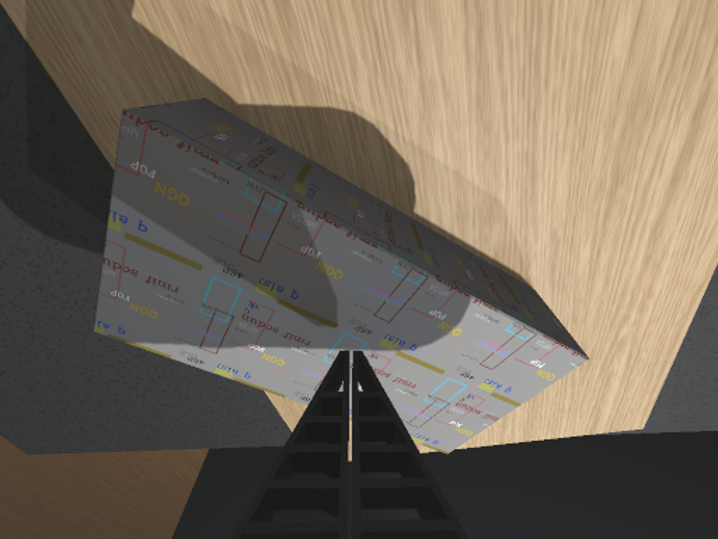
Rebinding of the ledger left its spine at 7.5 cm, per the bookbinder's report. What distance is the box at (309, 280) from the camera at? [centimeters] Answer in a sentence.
The camera is 11.3 cm from the box at (309, 280).

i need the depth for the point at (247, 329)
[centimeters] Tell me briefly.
Looks like 12.7 cm.

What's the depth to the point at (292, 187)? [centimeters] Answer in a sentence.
It's about 10.4 cm away.

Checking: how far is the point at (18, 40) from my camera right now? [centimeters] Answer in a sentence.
The point at (18, 40) sits about 11.9 cm away.

